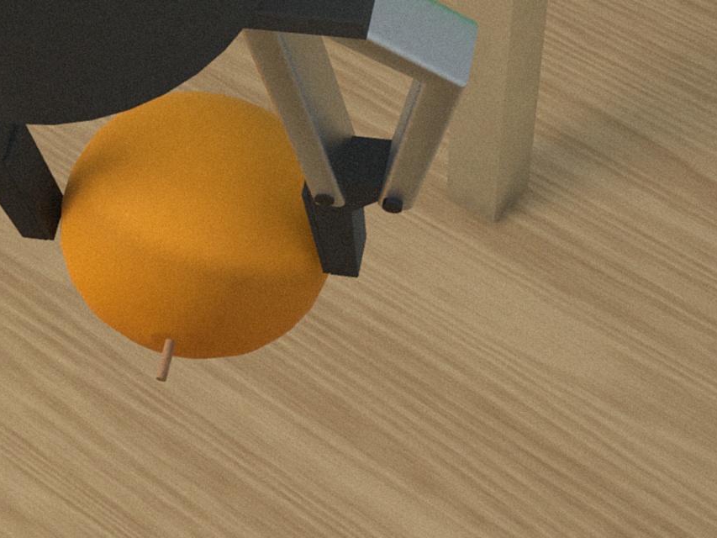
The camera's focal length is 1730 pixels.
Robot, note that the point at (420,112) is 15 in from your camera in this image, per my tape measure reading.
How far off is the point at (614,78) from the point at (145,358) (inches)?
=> 27.4
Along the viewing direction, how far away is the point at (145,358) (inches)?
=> 73.2
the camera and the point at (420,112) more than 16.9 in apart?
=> Nope
